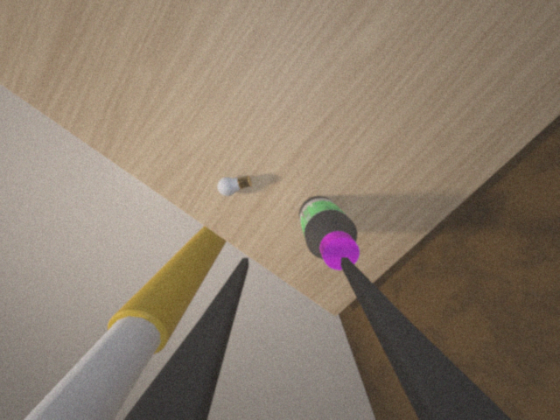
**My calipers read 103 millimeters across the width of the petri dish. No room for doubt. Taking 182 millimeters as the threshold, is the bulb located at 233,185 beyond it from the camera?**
yes

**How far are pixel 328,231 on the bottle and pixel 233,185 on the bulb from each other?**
124 millimeters

